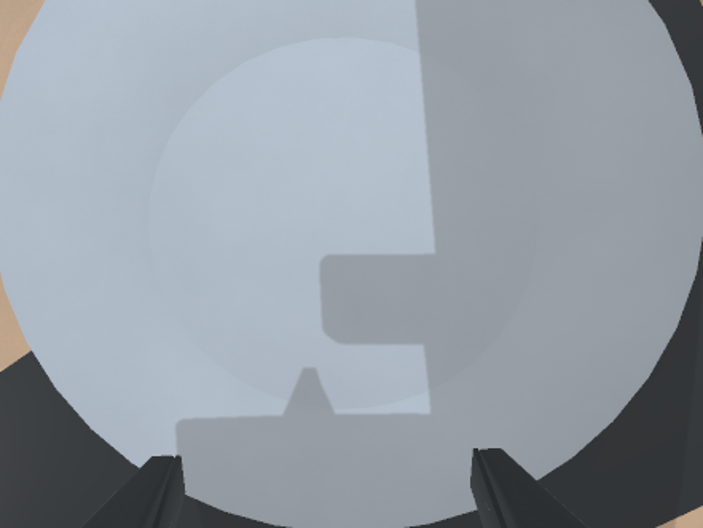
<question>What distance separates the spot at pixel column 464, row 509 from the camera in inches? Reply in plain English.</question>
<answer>Depth: 10.4 inches.</answer>
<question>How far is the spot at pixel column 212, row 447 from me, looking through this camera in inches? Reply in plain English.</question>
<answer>10.1 inches from the camera.</answer>
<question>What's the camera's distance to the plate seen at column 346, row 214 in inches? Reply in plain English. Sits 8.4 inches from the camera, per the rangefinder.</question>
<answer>The answer is 8.4 inches.</answer>
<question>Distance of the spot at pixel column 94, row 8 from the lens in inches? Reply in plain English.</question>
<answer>The depth is 7.1 inches.</answer>
